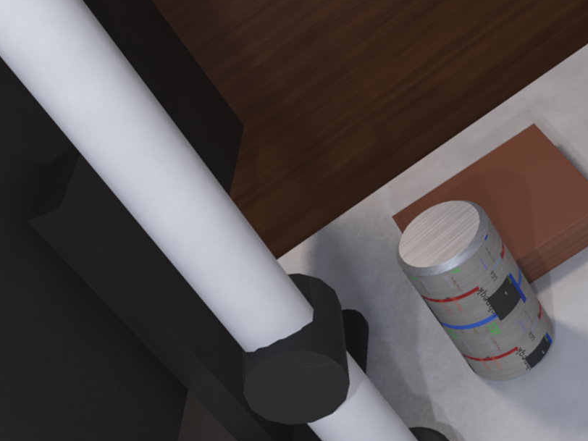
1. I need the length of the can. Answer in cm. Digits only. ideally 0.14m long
13.2
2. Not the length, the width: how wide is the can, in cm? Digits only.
6.4
